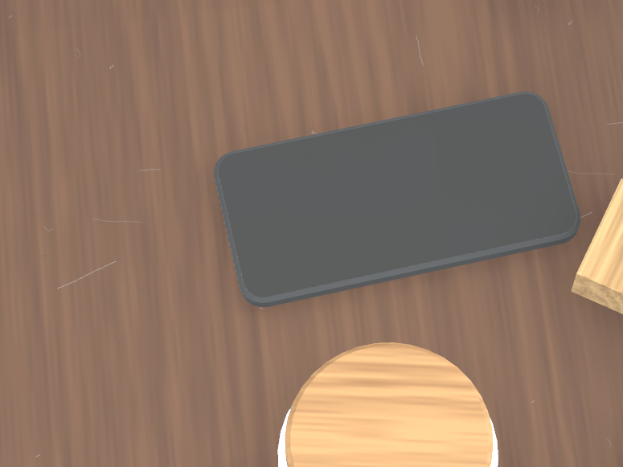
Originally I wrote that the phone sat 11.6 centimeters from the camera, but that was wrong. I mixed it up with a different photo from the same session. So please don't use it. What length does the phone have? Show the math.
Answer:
Depth: about 77.4 cm
Endpoints: (228, 233), (563, 161)
Size in the image = sqrt((563 - 228)^2 + (233 - 161)^2) = 343 px
Focal length: about 1800 px
Physical size = depth * size in the image / focal length = 77.4 * 343 / 1800 = 14.7 cm
